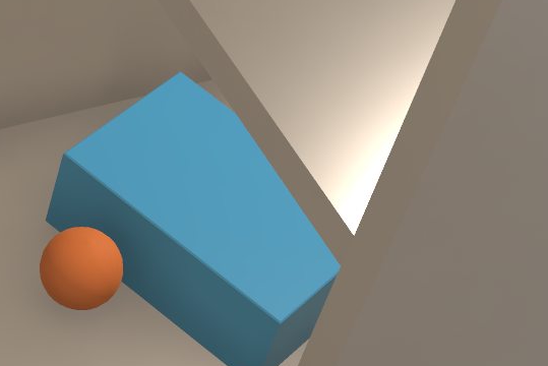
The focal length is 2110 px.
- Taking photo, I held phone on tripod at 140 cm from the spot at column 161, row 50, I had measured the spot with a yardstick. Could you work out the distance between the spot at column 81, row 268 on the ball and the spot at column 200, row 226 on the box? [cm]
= 7.7
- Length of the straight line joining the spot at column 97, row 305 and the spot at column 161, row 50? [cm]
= 20.9
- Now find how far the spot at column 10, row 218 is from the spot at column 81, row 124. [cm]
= 10.1
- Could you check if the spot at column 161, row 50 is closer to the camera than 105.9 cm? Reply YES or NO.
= NO
